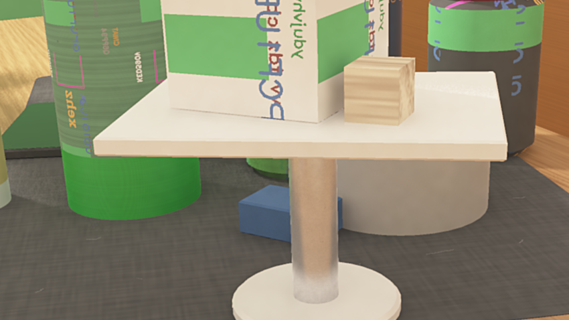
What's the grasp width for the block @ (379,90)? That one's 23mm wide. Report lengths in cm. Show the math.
Real size = 2.3 cm, as given
No estimate is needed, so the answer is 2.3 cm.
